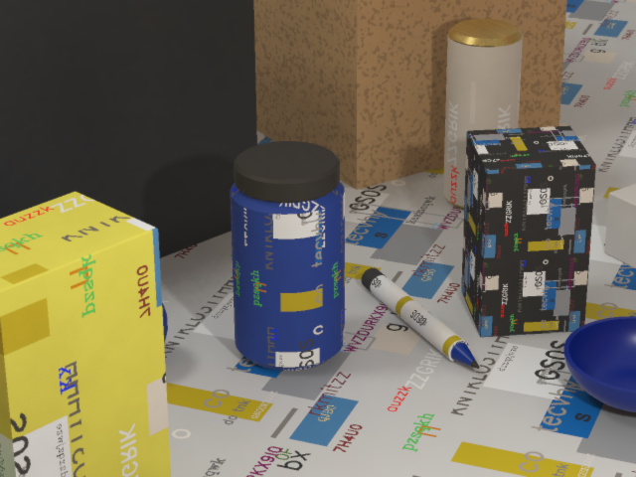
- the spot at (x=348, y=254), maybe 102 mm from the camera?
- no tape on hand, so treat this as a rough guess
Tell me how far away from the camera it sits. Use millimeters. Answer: 1162
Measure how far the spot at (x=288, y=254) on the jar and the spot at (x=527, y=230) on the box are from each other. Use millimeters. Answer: 154
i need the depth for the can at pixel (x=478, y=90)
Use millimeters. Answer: 1181
